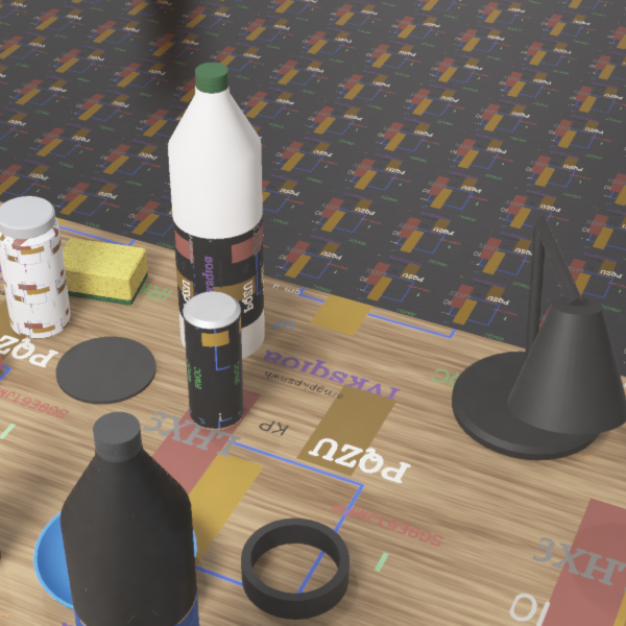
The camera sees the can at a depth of 124.5 centimetres.
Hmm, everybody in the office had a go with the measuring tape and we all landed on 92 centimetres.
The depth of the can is 92 centimetres.
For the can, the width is 3.7 centimetres.
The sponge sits 106.9 centimetres from the camera.
